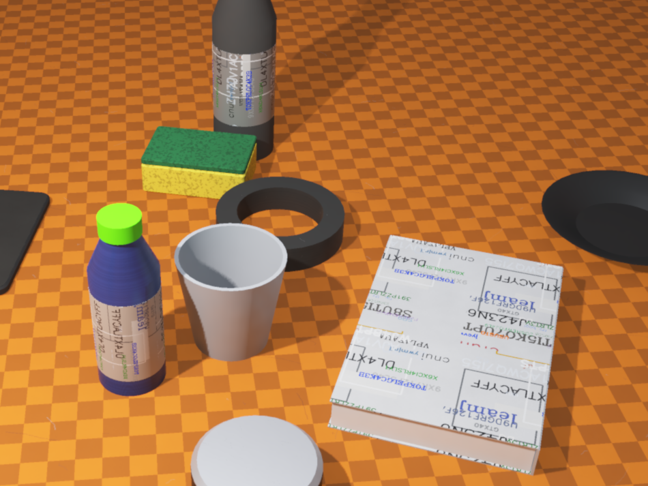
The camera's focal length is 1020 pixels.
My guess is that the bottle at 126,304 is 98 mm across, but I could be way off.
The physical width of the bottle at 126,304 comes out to 49 mm.
